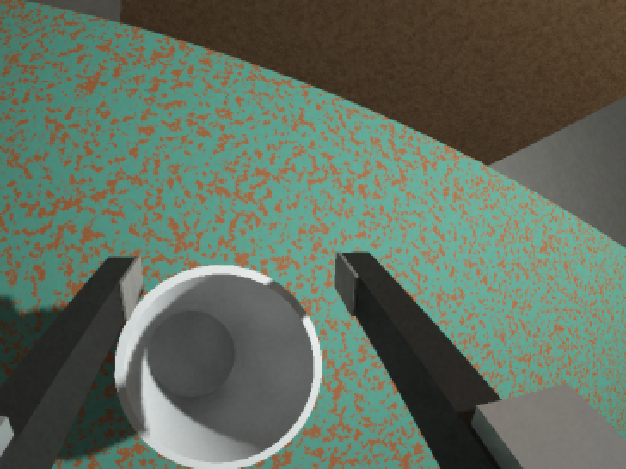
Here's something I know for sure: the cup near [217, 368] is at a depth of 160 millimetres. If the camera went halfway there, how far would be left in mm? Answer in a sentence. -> Going by the figure you gave, it's 80 millimetres.
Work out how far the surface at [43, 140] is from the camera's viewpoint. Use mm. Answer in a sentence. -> It's 150 millimetres away.
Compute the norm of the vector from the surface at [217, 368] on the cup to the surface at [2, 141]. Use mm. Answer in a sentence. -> It comes to 136 millimetres.
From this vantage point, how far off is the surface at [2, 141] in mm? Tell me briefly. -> 141 millimetres.
